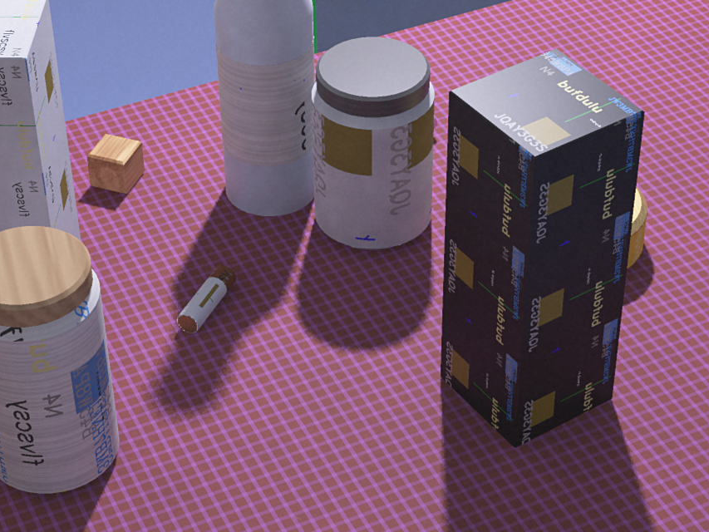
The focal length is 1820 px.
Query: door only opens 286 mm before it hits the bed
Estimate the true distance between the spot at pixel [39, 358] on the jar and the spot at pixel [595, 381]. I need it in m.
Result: ~0.31 metres.
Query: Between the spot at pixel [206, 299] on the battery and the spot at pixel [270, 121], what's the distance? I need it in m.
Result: ~0.12 metres.
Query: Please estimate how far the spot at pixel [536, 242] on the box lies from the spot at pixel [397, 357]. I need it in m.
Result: ~0.175 metres.
